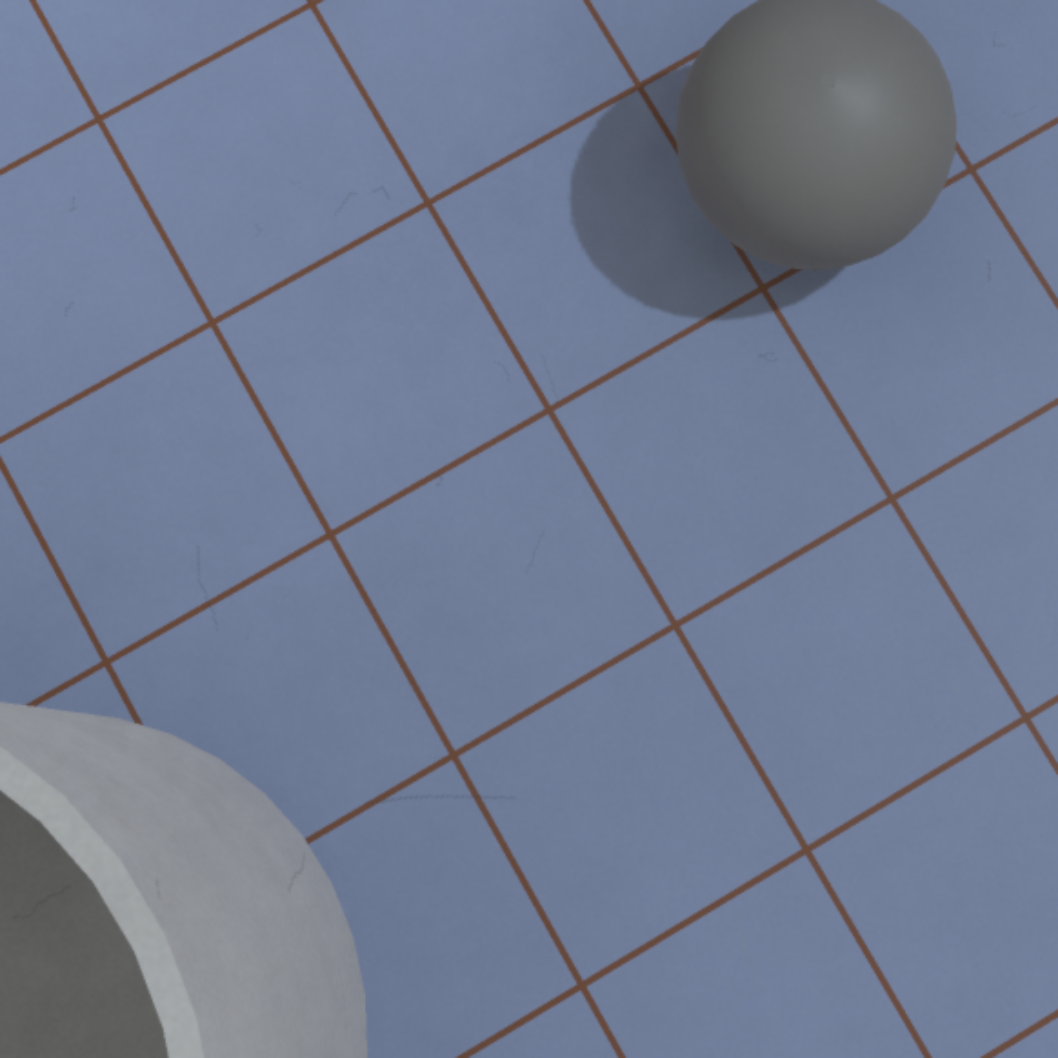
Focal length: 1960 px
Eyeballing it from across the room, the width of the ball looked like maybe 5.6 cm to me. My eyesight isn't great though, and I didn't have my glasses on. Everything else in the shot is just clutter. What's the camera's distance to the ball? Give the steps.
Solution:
Actual size ≈ 3.6 cm
Edge pixels: (717, 228), (915, 30)
Apparent size = √((915 − 717)² + (228 − 30)²) = 280 px
Depth = focal length × actual size ÷ apparent size = 1960 × 3.6 ÷ 280 = 25.2 cm
